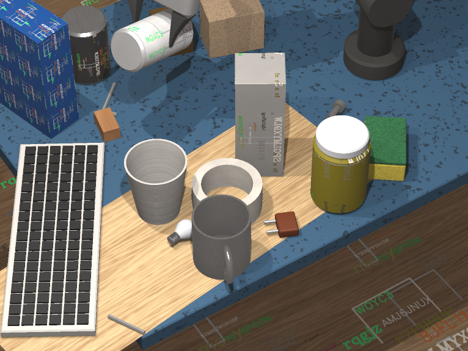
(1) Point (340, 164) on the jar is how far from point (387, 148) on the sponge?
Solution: 0.14m
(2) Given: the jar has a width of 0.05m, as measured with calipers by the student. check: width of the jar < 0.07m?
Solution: yes
